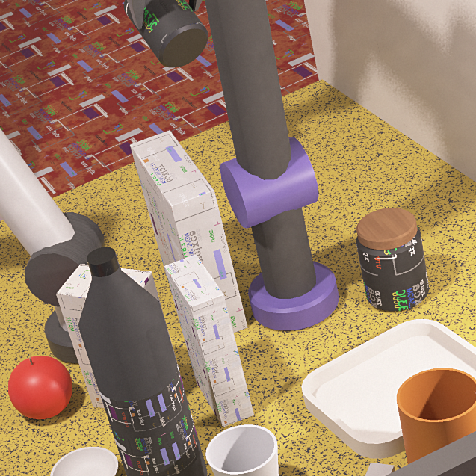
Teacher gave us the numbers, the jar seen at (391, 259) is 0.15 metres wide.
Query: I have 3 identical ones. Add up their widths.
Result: 0.45 metres.
